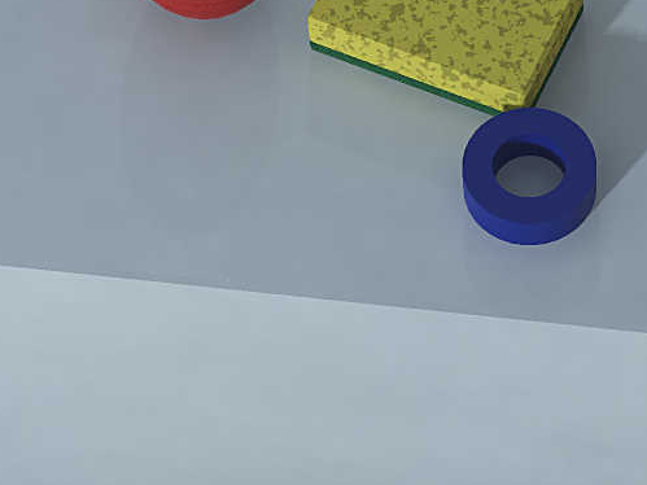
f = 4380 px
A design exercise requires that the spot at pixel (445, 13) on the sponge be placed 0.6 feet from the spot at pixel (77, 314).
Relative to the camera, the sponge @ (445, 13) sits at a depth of 6.3 feet.
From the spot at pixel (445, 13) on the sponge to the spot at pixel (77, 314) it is 0.7 feet.
